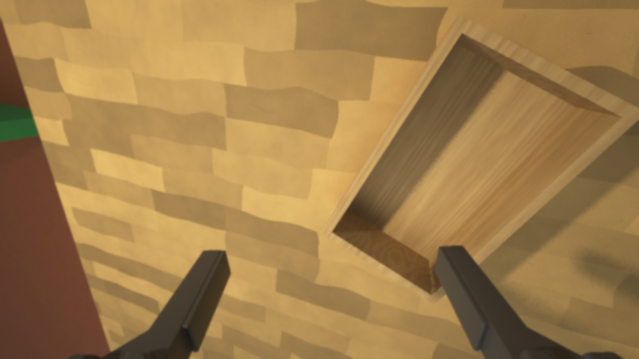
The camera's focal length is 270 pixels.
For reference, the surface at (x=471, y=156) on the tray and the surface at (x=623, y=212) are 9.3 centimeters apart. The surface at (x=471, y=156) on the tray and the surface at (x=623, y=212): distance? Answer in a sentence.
It's 9.3 centimeters, as stated.

